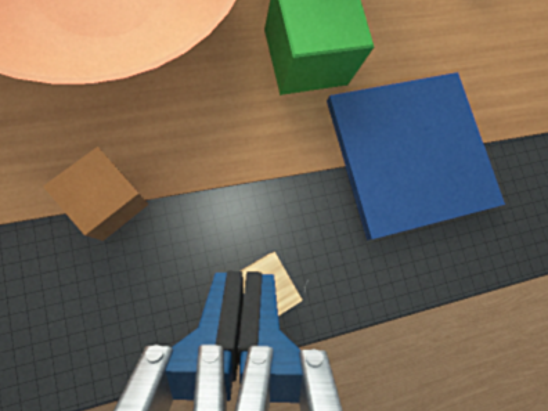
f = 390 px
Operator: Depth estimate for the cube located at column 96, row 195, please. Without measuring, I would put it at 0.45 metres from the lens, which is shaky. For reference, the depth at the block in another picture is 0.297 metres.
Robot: 0.191 metres.
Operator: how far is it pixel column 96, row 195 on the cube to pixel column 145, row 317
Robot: 0.073 metres.
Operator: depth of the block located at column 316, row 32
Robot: 0.207 metres.
